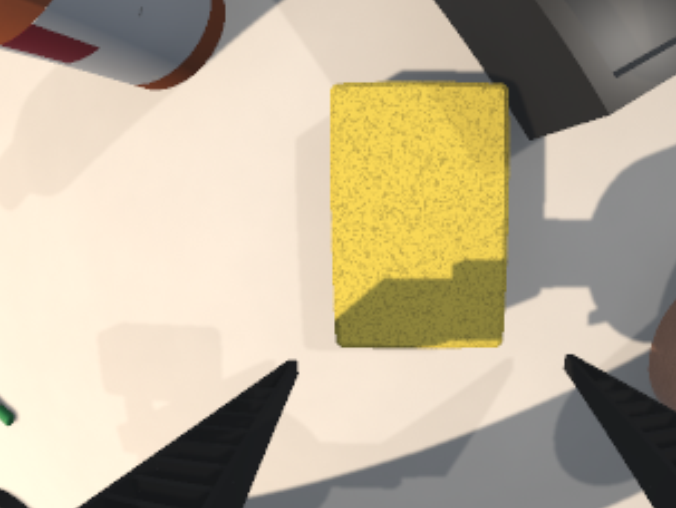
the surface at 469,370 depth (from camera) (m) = 0.175
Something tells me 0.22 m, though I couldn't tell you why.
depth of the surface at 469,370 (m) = 0.175
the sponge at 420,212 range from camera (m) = 0.134
